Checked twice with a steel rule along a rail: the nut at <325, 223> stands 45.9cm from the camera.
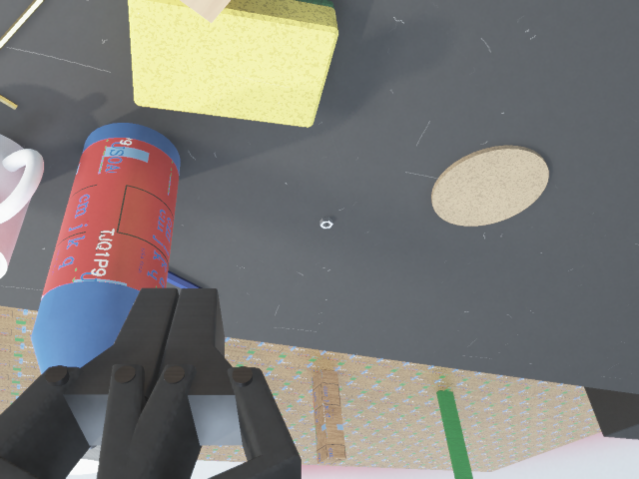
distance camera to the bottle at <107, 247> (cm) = 29.2
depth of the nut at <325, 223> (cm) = 45.9
